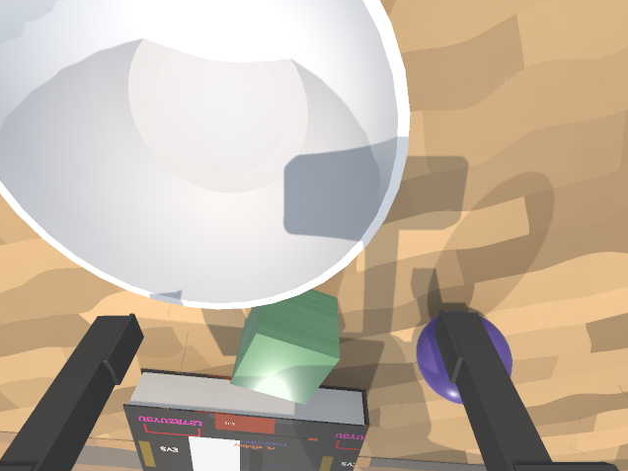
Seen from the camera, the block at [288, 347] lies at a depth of 15 cm.
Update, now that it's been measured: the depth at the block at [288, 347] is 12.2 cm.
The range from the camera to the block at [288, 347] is 12.2 cm.
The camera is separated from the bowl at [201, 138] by 11.1 cm.
